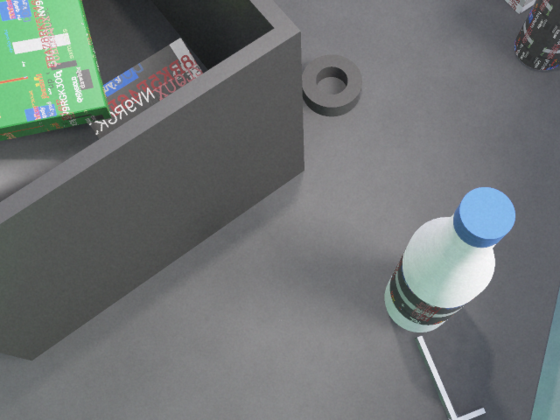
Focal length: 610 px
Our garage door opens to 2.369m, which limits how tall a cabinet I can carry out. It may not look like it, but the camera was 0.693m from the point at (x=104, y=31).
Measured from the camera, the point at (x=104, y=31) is 0.693m away.
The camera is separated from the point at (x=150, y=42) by 0.685m.
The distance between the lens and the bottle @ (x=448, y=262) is 0.398m.
